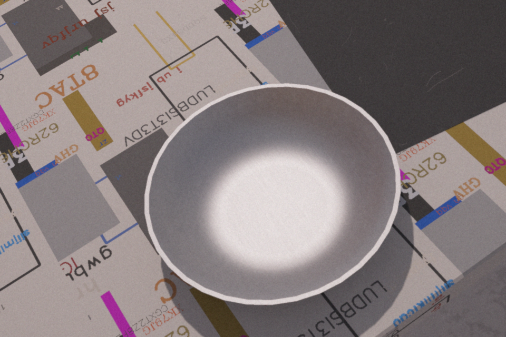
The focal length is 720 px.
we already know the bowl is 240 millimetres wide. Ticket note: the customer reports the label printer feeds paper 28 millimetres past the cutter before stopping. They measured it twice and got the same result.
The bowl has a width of 240 millimetres.
